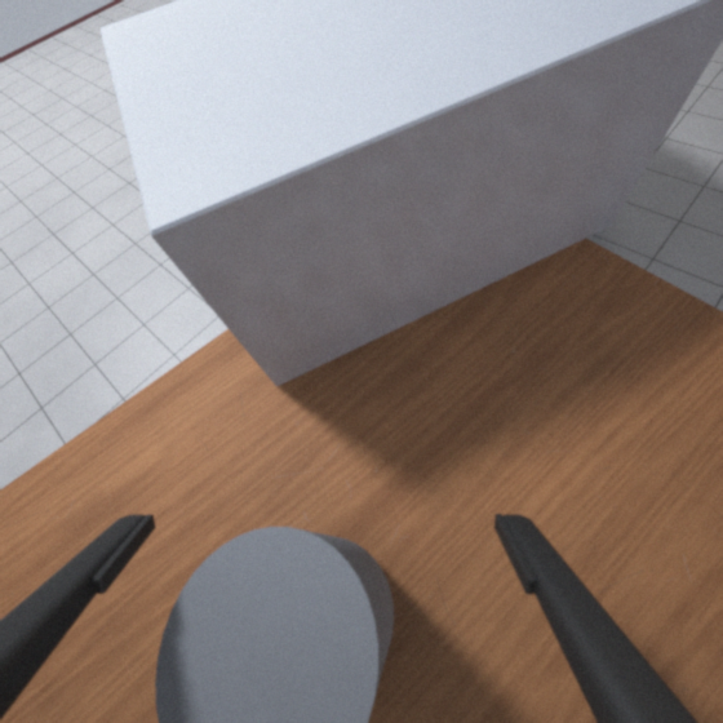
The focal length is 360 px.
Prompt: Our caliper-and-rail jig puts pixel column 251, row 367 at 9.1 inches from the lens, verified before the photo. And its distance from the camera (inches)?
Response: 9.1 inches

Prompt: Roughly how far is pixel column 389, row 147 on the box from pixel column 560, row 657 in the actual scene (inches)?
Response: 8.3 inches

